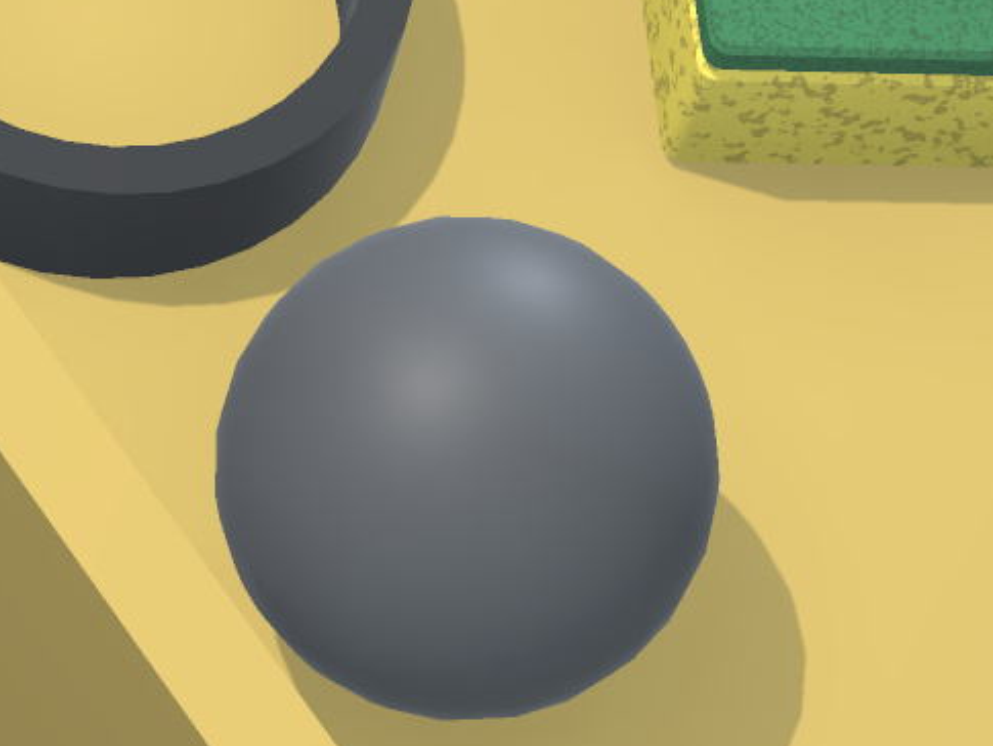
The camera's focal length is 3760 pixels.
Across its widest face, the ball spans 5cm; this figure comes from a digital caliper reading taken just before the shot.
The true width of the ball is 5cm.
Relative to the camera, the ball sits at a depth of 36cm.
